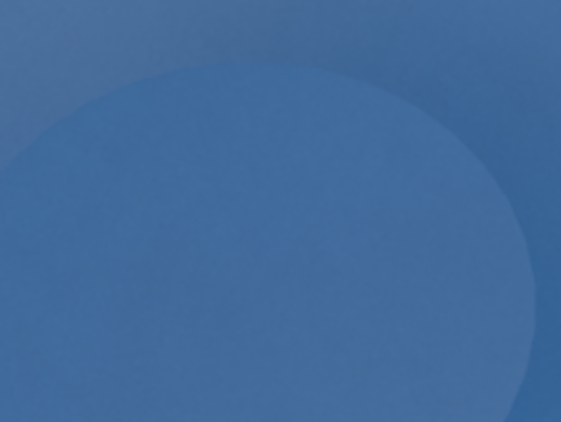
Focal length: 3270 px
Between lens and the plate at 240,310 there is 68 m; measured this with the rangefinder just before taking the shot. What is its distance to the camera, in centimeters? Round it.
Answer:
Roughly 68 centimetres. The 68 m figure must have the wrong number or unit.
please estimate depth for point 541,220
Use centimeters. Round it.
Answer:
The camera is 69 centimetres from point 541,220.
